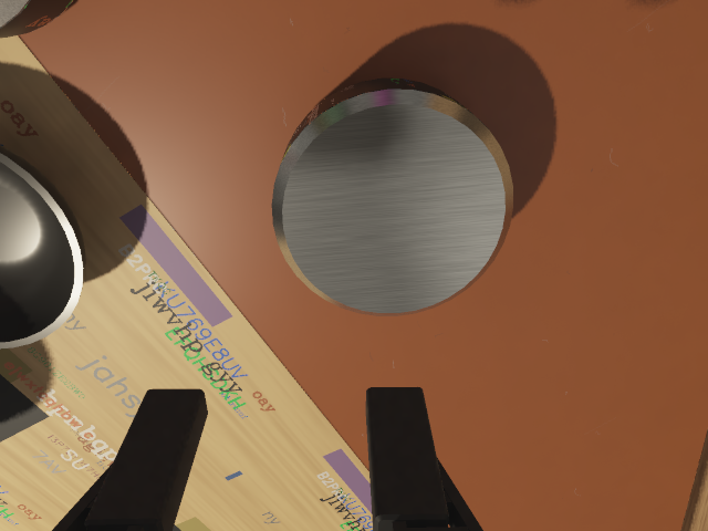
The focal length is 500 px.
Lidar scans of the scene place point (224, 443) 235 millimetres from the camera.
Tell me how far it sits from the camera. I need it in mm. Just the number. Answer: 235
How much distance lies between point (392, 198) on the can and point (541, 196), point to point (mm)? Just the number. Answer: 67
